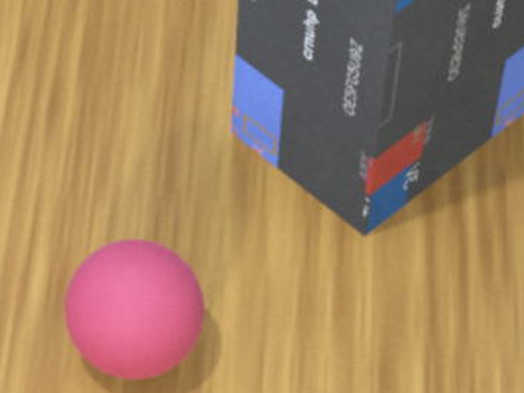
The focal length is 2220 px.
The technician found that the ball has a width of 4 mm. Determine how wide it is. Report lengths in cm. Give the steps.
4 mm can't be right, so I'll go by the picture.
Distance ~ 62.4 cm
Edges: (85, 260), (184, 359)
Size in pixels = sqrt((184 - 85)**2 + (359 - 260)**2) = 140 px
Physical size = distance * size in pixels / focal length = 62.4 * 140 / 2220 = 3.9 cm
